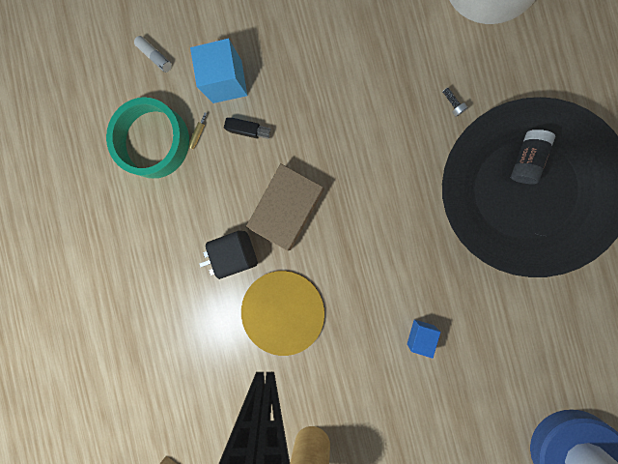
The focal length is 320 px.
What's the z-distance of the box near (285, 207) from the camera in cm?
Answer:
Roughly 35.8 cm.
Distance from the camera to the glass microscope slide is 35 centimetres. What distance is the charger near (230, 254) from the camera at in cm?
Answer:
It's 34.6 cm away.
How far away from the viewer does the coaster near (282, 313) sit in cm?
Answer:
Its depth is about 37.7 cm.
